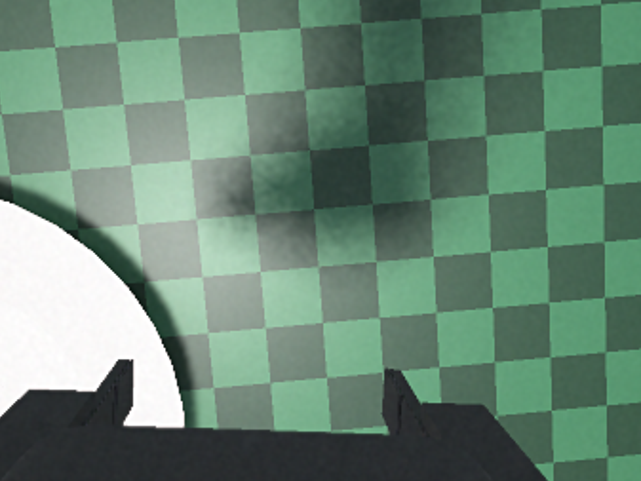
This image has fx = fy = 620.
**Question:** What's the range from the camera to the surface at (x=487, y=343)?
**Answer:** Looks like 335 mm.

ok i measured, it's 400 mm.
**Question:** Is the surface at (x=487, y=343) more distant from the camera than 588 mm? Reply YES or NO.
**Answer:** NO.

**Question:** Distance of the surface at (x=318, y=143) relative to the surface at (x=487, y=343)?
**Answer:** Straight line: 165 mm.

